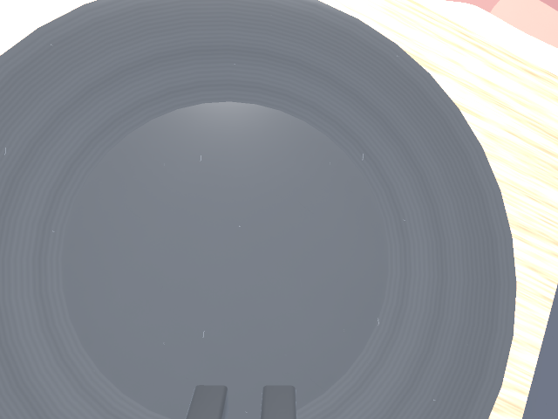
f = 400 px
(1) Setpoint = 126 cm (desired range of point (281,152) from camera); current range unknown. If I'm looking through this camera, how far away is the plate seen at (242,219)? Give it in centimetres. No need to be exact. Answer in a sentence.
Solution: It's 19 cm away.
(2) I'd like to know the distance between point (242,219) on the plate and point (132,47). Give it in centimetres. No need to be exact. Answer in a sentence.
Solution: They're about 10 cm apart.
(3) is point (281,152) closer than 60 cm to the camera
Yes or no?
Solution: yes
